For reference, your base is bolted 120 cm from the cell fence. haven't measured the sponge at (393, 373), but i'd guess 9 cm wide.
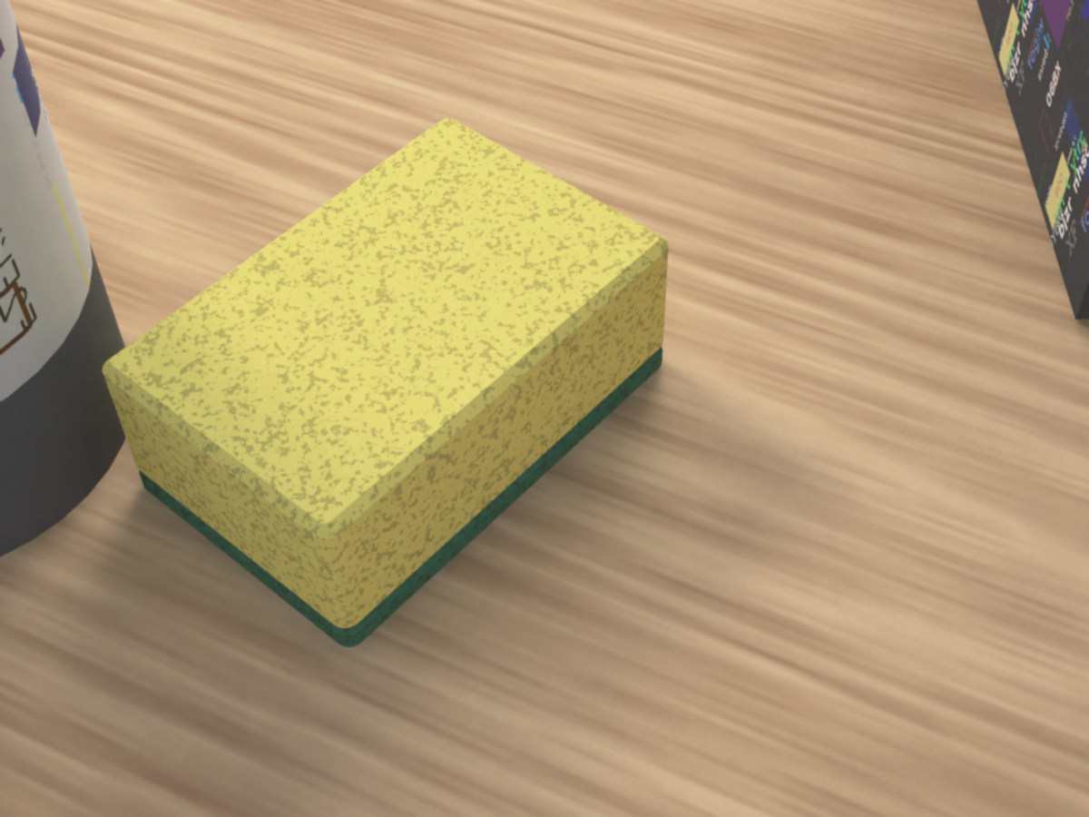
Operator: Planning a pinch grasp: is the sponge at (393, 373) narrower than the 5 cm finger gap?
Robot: Nope.
